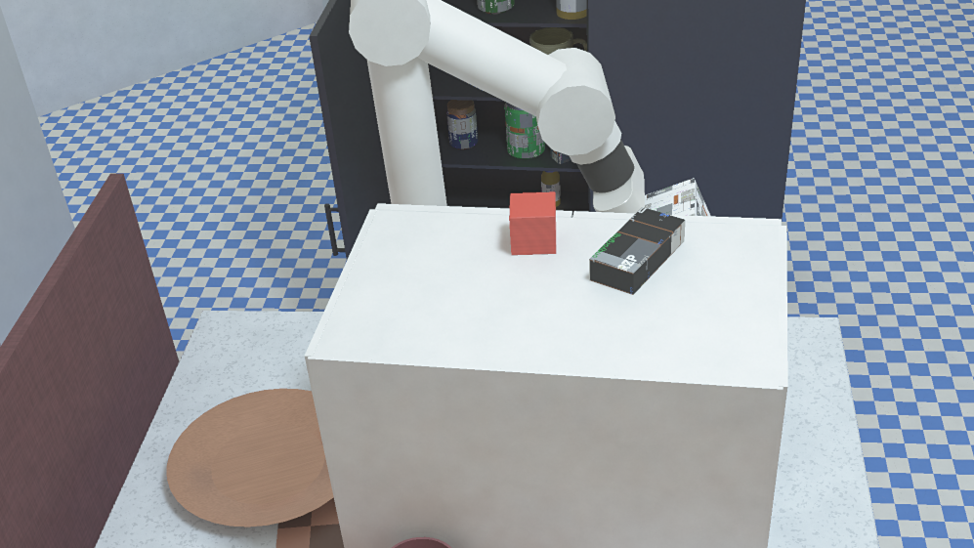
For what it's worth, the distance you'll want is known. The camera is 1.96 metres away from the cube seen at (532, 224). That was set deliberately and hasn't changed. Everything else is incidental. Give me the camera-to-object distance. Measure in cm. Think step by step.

Distance from the camera = 196.0 cm (from the question)
No estimate is needed, so the answer is 196.0 cm.
